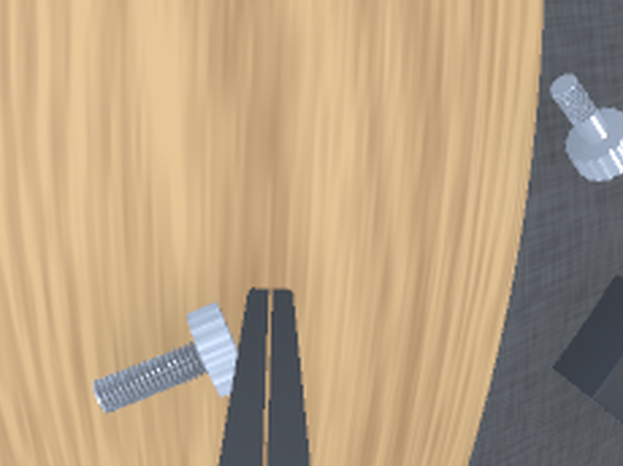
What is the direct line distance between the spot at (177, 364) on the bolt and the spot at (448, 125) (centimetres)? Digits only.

12.1

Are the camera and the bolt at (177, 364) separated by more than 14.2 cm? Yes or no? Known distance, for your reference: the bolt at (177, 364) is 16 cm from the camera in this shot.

Yes.

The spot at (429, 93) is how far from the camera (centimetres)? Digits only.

17.9

